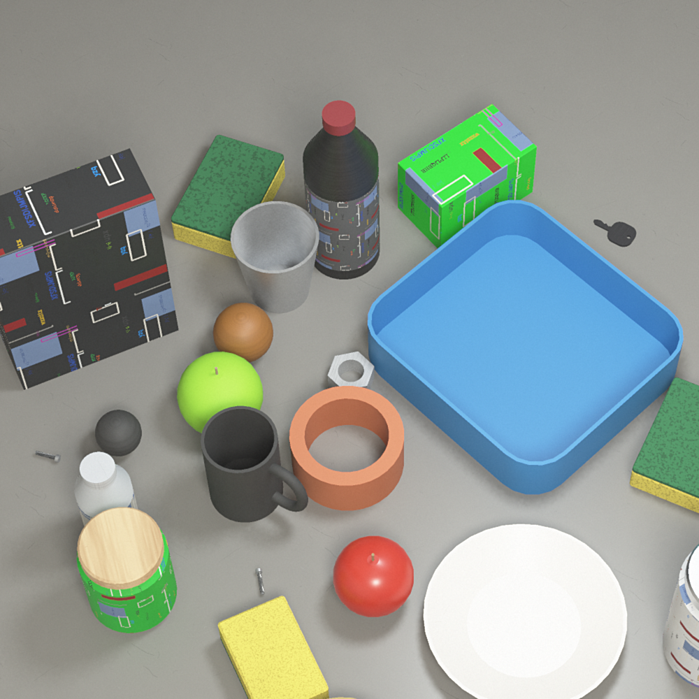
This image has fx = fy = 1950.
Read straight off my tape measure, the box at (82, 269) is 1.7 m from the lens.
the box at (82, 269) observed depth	1.7 m
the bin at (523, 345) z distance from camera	1.8 m
